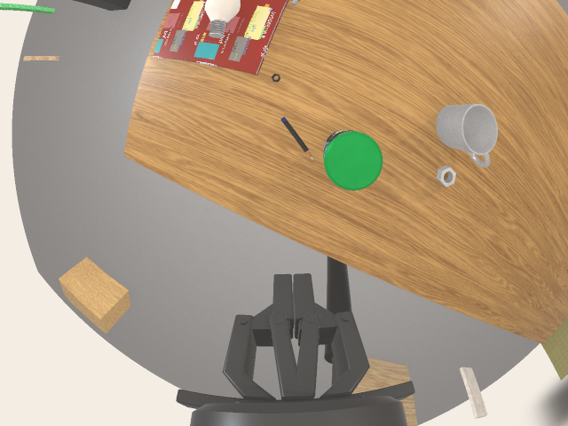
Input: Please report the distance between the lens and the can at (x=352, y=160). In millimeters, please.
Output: About 256 millimeters.
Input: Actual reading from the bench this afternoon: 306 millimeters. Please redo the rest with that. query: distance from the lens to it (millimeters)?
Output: That's 306 millimeters.
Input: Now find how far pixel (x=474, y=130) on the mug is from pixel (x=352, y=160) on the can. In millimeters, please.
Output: It comes to 314 millimeters.
